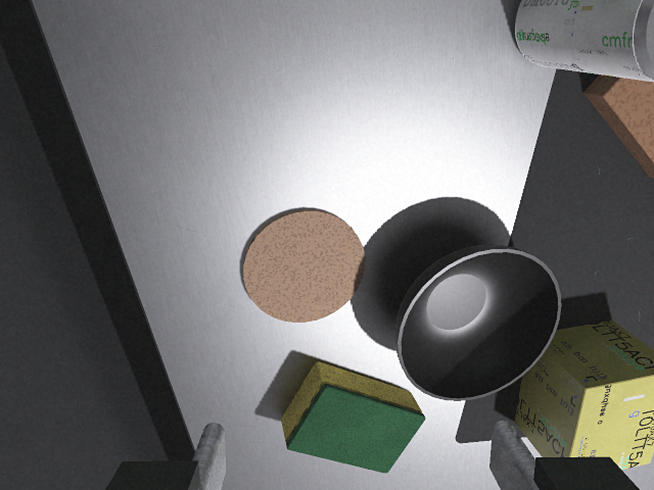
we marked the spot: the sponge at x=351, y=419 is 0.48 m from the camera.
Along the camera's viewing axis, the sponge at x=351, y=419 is 0.48 m out.
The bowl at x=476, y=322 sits 0.515 m from the camera.
